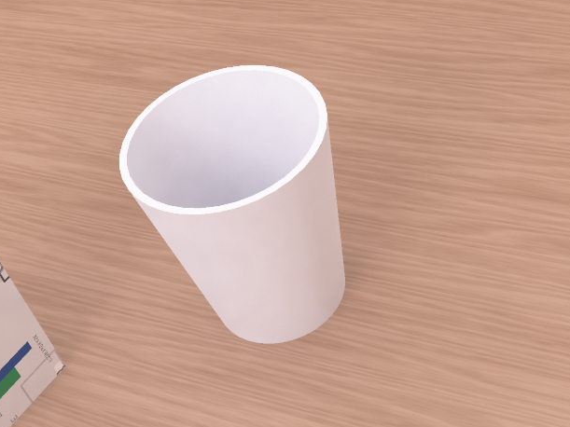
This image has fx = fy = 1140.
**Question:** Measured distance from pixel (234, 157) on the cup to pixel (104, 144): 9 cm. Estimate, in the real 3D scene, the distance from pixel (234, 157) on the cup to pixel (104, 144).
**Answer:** 9 cm

